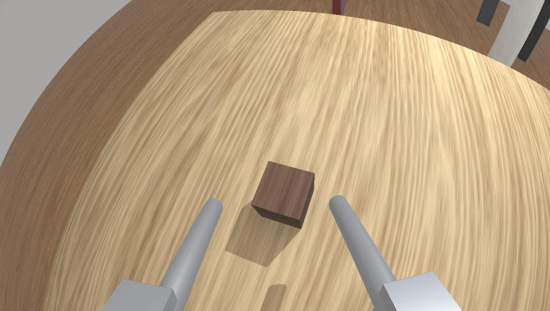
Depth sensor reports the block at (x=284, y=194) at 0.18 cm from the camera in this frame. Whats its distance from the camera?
I think there's been a mix-up: it looks like 0.184 meters, not 0.18 cm.
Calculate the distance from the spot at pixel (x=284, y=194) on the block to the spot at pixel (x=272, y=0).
2.37 meters
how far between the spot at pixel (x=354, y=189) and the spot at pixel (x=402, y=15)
2.184 meters
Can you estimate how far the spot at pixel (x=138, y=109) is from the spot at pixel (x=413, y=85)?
0.429 meters
